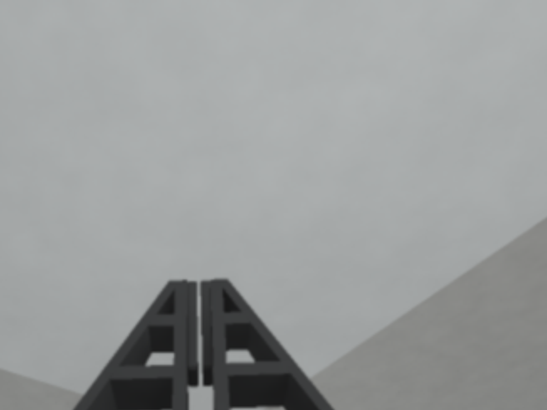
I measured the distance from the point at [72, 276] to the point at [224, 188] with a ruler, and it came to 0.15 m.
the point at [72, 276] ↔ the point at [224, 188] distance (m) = 0.15
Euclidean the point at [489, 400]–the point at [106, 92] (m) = 1.713
